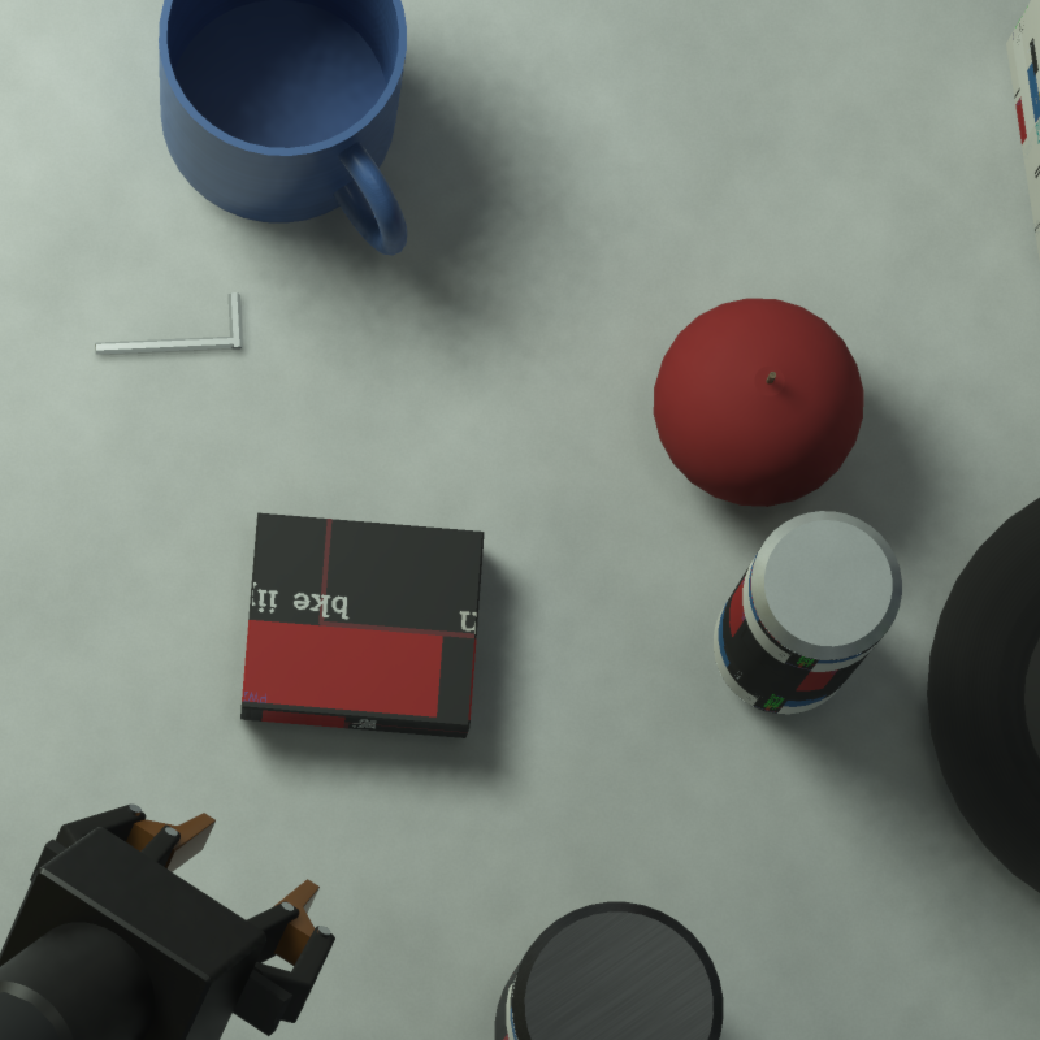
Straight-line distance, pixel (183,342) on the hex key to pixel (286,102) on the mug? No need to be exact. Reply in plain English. Roughly 0.1 m.
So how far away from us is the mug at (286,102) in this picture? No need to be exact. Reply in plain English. It's roughly 1.9 m from the lens.
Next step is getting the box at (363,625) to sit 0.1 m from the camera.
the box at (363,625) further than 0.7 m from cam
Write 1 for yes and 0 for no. 1
